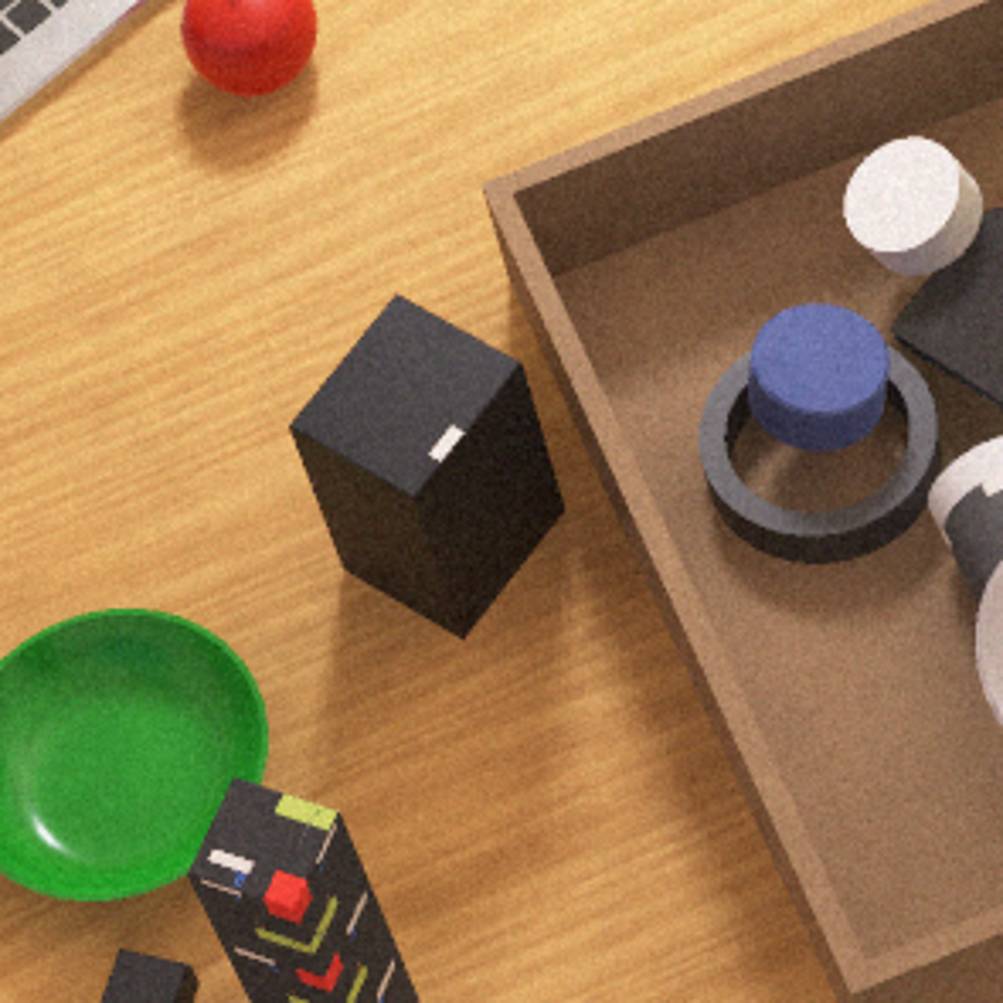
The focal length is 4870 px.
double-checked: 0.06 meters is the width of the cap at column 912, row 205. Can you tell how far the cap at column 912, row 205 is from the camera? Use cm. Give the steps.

Actual size = 6.0 cm (from the question)
Opposite edges: (867, 159), (960, 253)
Size in the image = √((960 - 867)² + (253 - 159)²) = 132 px
Depth = focal length · actual size / size in the image = 4870 · 6.0 / 132 = 221.4 cm
